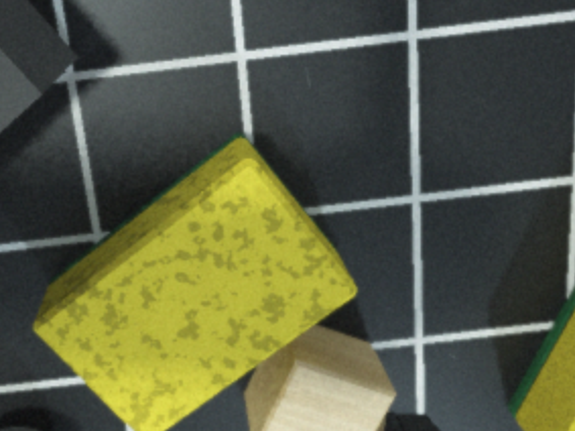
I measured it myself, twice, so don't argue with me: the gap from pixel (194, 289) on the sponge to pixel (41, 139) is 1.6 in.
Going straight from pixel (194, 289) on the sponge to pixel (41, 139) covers 1.6 in.
